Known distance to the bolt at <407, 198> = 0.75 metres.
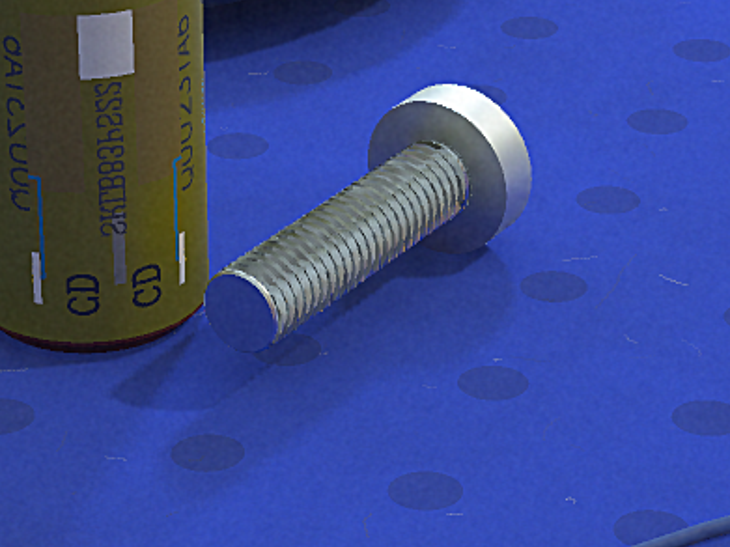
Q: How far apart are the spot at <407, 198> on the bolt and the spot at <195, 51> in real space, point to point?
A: 0.063 metres
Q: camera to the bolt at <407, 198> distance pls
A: 0.75 metres
